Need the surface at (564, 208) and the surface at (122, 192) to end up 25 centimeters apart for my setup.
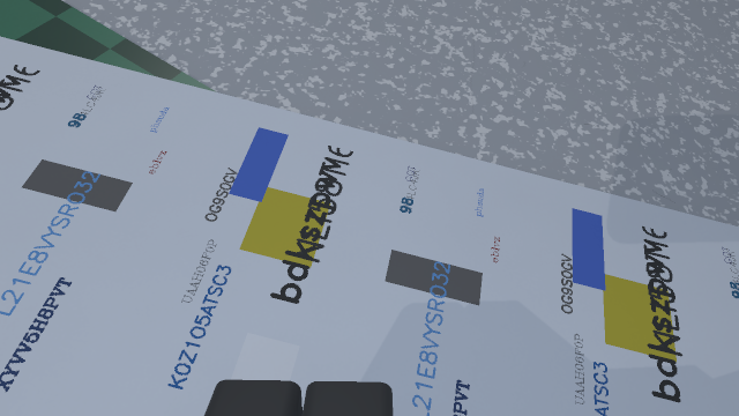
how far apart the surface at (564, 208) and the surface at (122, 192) 12 centimeters
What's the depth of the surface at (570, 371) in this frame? 13 centimeters
